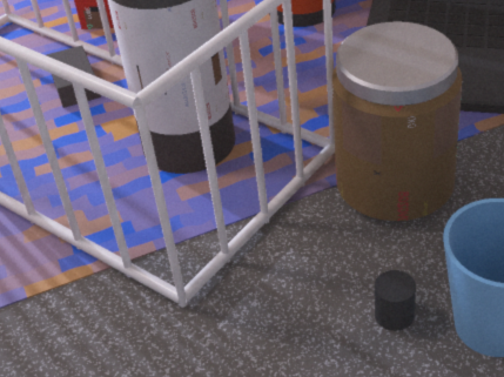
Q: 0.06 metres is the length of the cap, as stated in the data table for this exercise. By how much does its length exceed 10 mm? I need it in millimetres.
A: 50 mm
